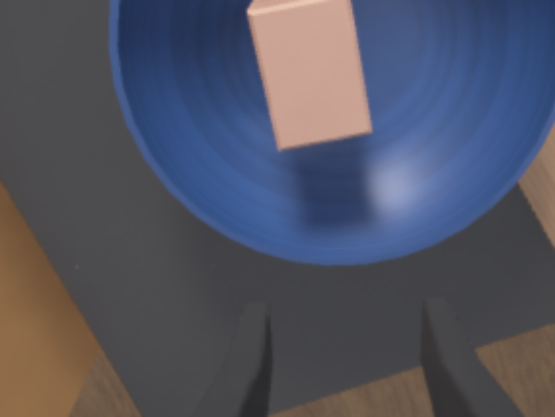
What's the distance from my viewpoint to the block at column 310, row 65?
21.2 centimetres
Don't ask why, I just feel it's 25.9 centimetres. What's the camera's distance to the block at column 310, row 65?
21.2 centimetres
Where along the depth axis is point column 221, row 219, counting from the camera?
25.1 centimetres
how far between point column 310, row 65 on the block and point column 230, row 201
7.2 centimetres
